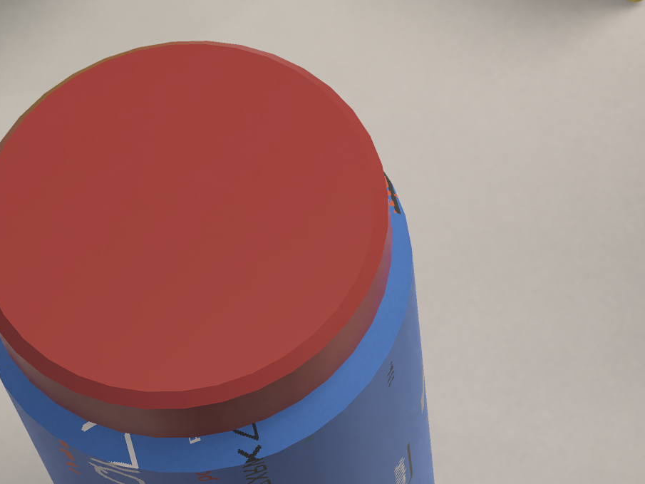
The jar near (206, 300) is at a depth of 12.9 inches.
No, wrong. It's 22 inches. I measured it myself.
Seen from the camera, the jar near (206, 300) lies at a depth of 22 inches.
